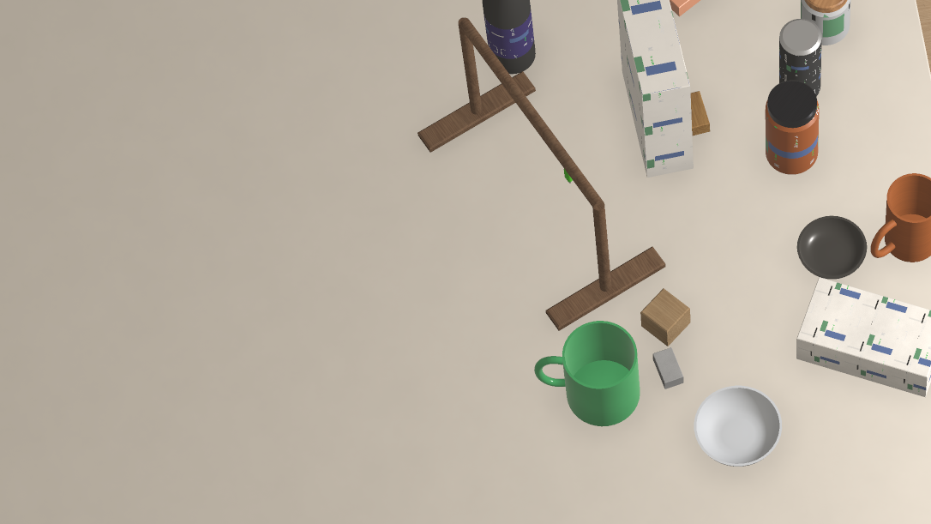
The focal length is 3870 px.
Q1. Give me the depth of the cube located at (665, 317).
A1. around 4.79 m

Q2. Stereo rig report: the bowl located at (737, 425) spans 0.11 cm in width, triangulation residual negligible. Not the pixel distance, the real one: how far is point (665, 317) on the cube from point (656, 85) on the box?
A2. around 0.29 m

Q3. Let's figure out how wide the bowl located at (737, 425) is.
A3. 0.11 cm can't be right. It looks like about 0.11 m.

